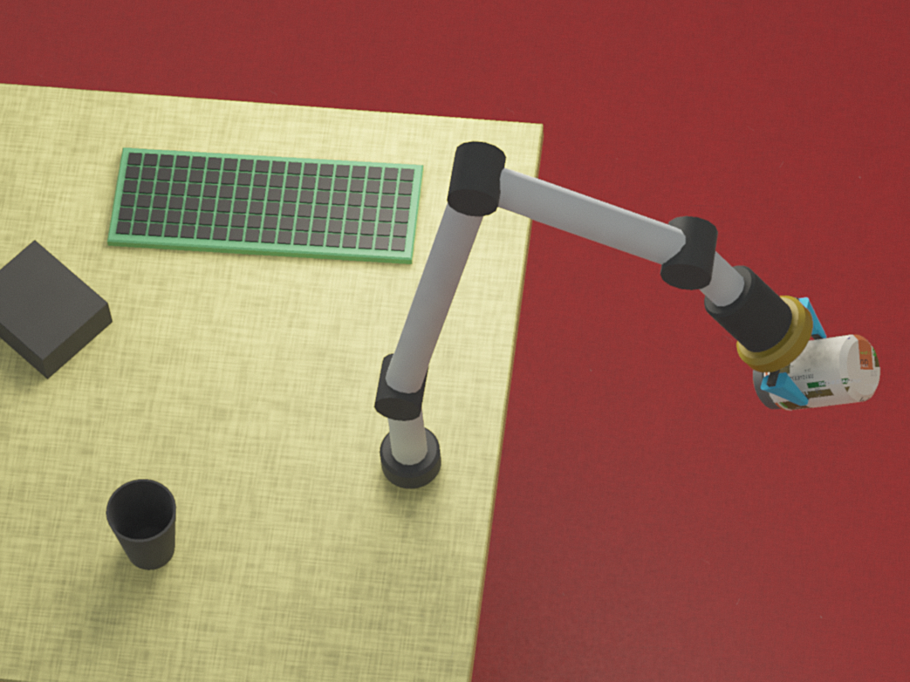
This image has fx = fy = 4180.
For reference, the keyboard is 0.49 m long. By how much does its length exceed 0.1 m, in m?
It works out to 0.39 m.
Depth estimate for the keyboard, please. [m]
The camera is 6.66 m from the keyboard.
